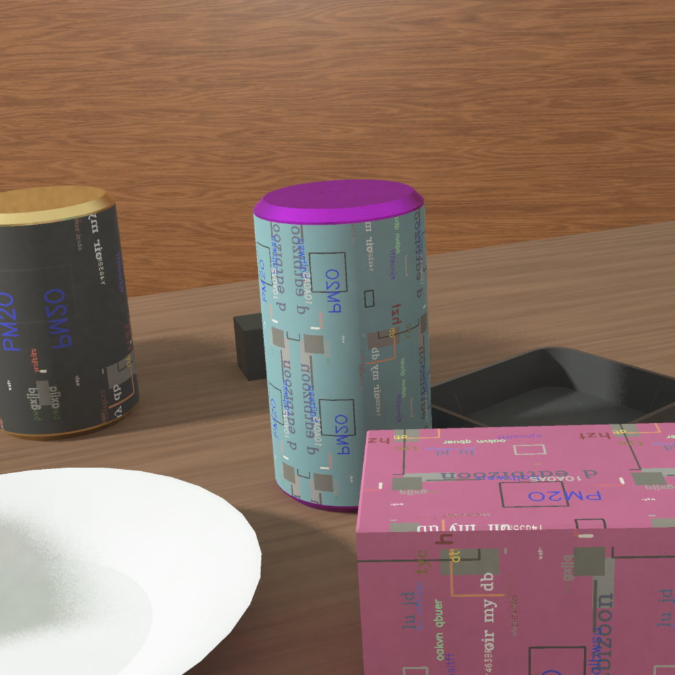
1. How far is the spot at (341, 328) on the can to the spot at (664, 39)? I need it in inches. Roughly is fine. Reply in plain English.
Around 102 in, point to point.
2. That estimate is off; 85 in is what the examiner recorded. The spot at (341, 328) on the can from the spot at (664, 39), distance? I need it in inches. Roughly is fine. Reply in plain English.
I get 85 in.
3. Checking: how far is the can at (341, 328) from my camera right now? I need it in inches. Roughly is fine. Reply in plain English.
Depth: 13 in.
